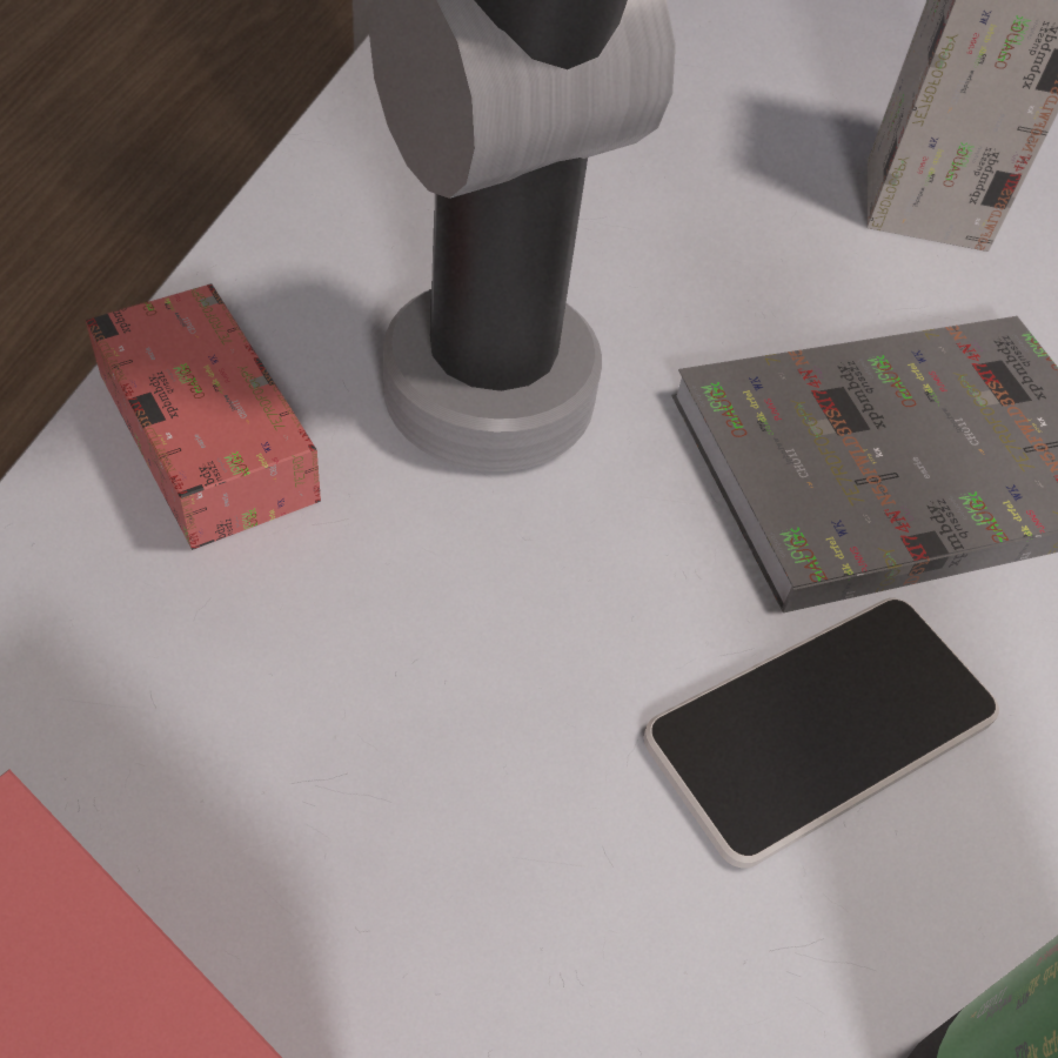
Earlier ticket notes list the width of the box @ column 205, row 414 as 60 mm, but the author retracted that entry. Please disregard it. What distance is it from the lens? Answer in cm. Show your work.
Actual size ≈ 6.3 cm
Edge pixels: (137, 445), (269, 376)
Size in the image = √((269 - 137)² + (445 - 376)²) = 149 px
Focal length ≈ 1170 px
Depth = focal length · actual size / size in the image = 1170 · 6.3 / 149 = 49.5 cm
